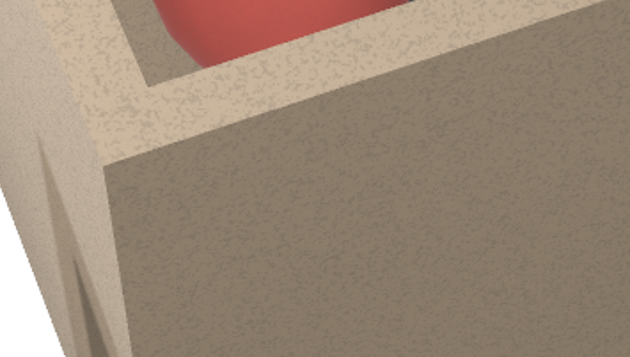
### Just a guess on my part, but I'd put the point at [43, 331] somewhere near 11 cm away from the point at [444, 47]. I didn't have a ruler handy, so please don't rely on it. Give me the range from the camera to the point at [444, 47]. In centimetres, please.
43.8 centimetres

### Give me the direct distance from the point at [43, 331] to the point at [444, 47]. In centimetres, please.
24.9 centimetres

